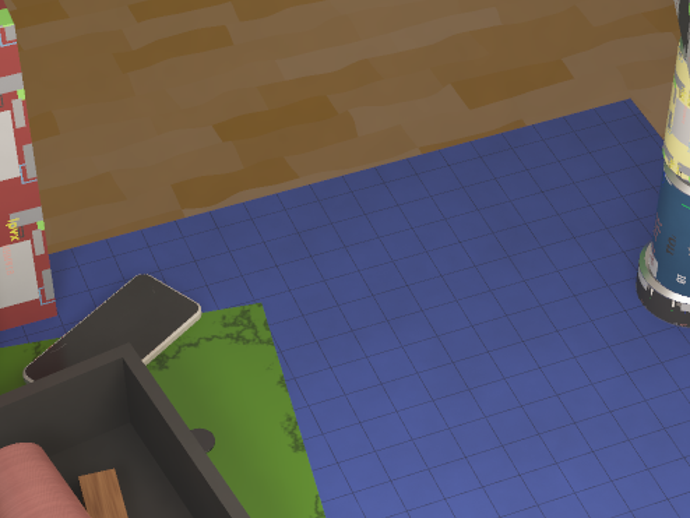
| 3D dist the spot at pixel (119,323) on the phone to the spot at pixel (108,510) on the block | 0.2 m |
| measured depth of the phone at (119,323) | 1.52 m |
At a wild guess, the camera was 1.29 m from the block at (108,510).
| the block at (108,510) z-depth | 1.36 m |
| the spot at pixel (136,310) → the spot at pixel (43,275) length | 0.08 m |
